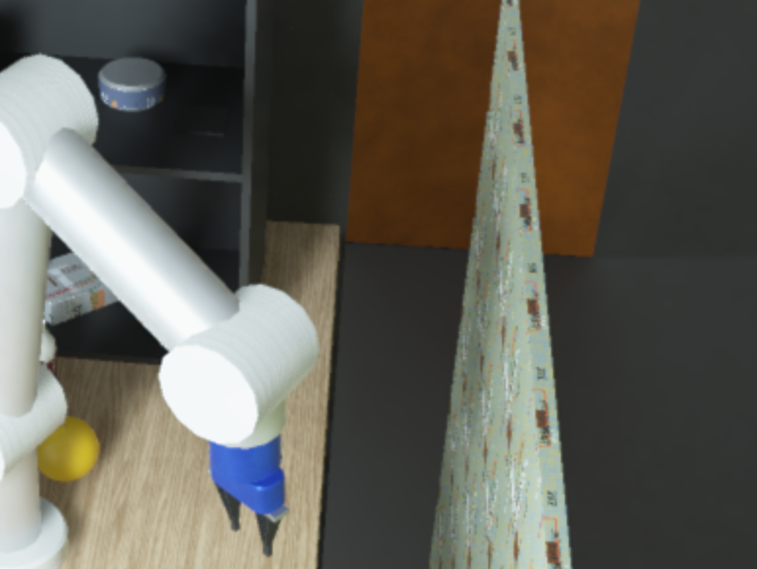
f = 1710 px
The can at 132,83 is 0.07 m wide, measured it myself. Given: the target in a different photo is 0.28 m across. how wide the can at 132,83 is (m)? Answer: 0.07 m
